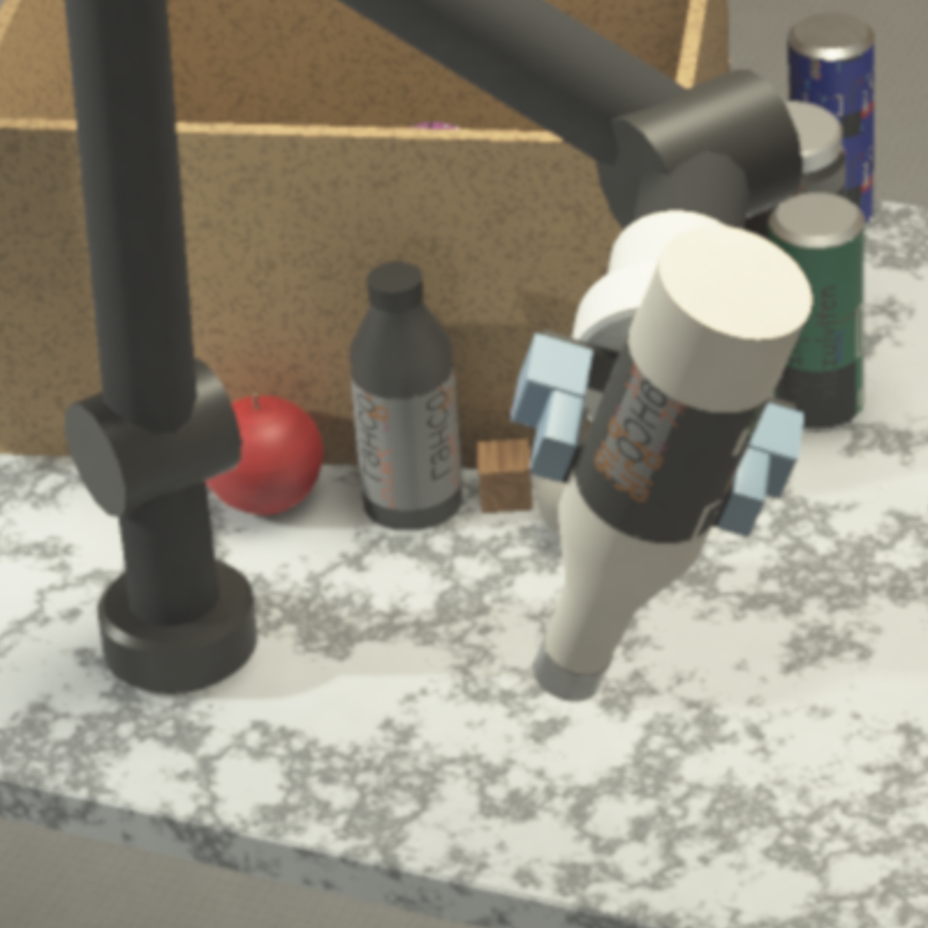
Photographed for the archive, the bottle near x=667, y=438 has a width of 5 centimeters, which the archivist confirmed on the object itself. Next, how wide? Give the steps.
True size: about 5.0 cm (given)
No estimate is needed, so the answer is 5.0 cm.
